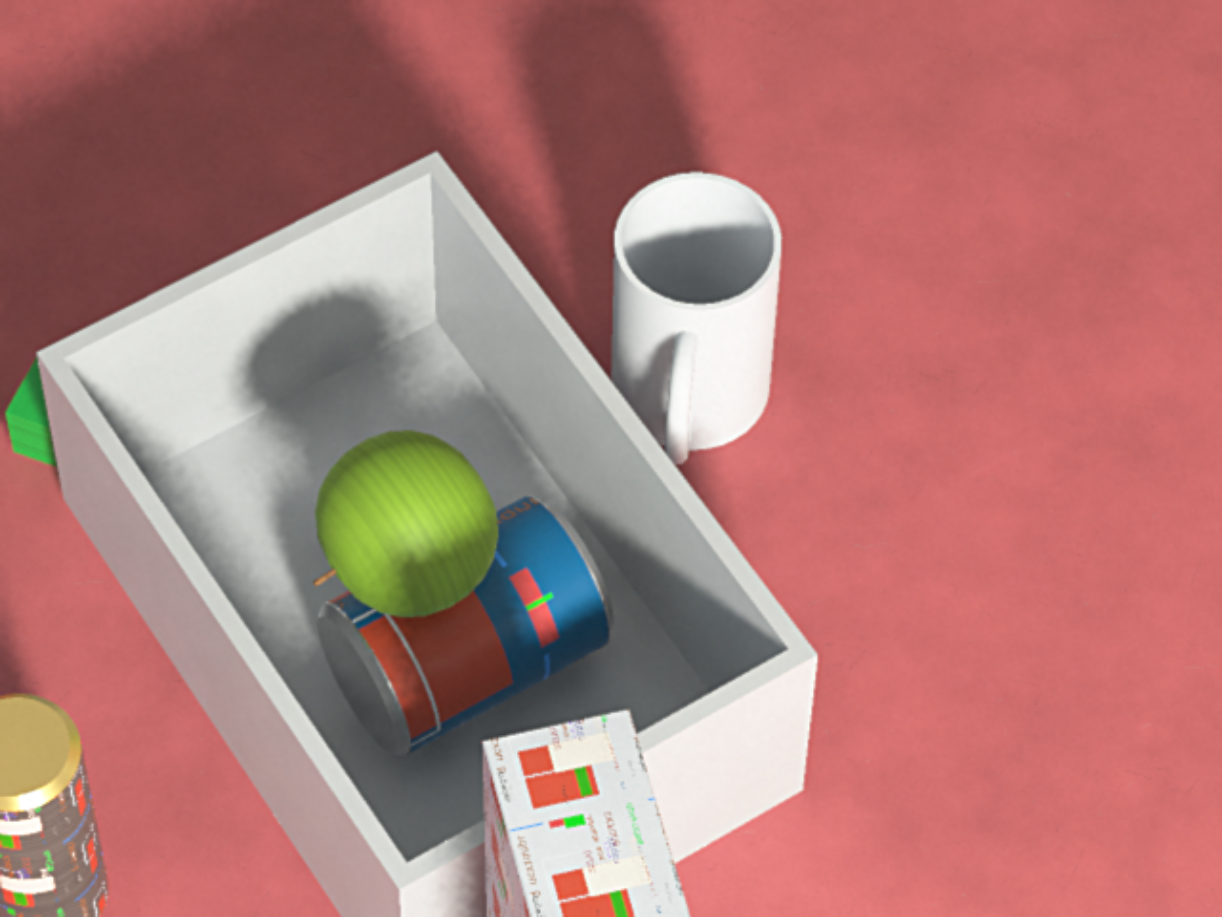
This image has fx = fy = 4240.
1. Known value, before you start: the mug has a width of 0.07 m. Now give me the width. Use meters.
0.07
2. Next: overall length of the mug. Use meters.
0.12
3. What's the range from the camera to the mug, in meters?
1.82
